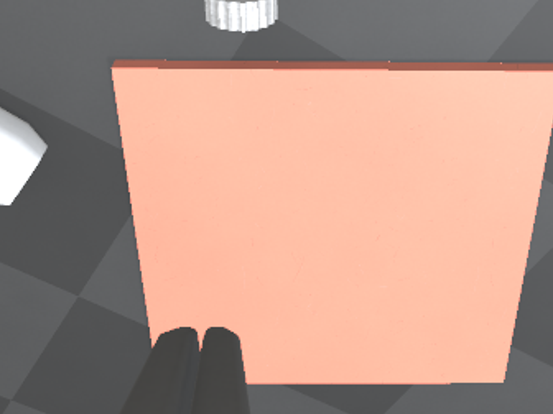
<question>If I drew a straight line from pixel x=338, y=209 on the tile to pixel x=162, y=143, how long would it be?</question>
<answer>Roughly 0.044 m.</answer>
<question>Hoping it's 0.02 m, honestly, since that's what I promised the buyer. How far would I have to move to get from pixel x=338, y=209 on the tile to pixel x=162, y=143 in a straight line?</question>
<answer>Approximately 0.044 m.</answer>
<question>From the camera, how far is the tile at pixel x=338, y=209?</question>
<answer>Approximately 0.198 m.</answer>
